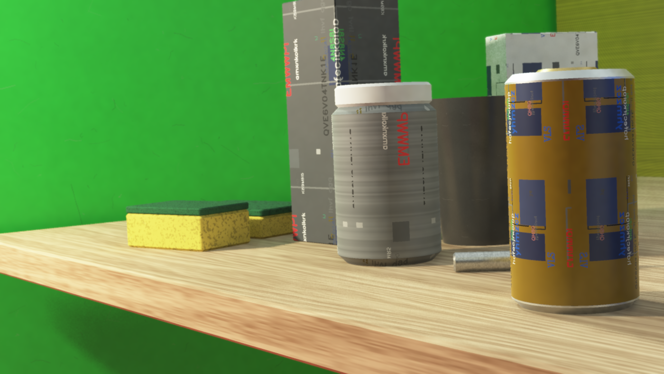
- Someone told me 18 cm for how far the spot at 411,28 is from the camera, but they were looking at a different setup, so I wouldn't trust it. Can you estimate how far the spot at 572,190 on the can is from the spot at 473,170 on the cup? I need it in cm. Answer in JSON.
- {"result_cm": 27.1}
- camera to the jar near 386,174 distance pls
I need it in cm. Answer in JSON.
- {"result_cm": 69.3}
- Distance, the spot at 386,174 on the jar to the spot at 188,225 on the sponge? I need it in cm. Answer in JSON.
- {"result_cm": 20.9}
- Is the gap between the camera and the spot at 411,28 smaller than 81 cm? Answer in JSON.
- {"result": false}
